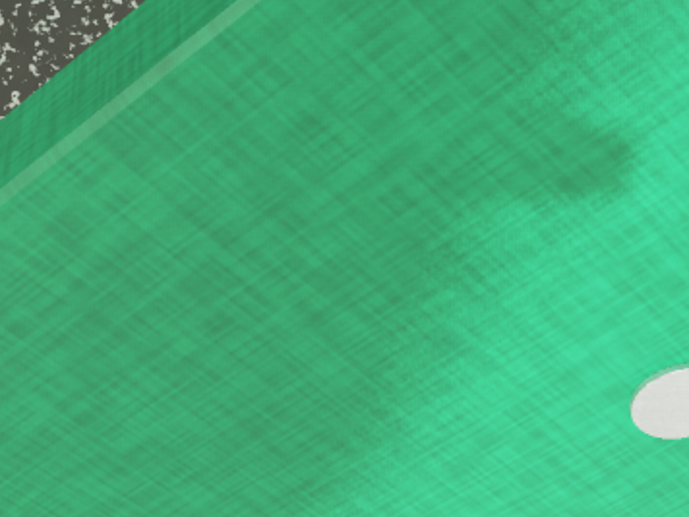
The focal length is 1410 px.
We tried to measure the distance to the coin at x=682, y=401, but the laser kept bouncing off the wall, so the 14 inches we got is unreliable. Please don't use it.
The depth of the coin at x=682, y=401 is 12.9 inches.
